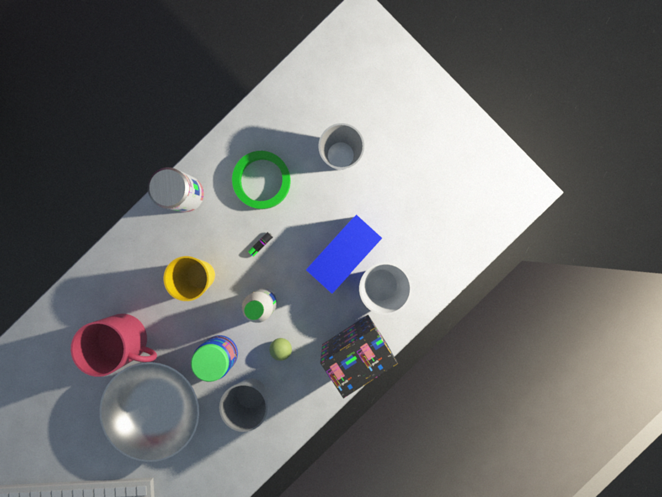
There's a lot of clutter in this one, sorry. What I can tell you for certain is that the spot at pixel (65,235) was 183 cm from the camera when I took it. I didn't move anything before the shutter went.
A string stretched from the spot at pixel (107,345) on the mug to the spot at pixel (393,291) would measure 52 cm.
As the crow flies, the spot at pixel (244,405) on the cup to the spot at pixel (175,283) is 26 cm.
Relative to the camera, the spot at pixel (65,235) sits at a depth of 183 cm.
